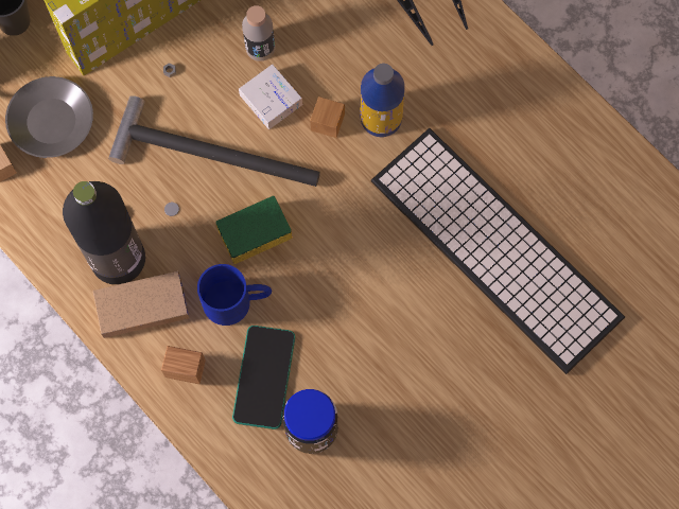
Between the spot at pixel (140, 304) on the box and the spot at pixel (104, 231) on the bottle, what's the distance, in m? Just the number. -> 0.22
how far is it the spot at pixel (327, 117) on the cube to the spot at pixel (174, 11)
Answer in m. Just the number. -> 0.32
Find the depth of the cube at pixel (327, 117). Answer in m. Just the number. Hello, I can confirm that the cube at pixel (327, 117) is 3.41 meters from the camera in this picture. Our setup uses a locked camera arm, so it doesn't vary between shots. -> 3.41
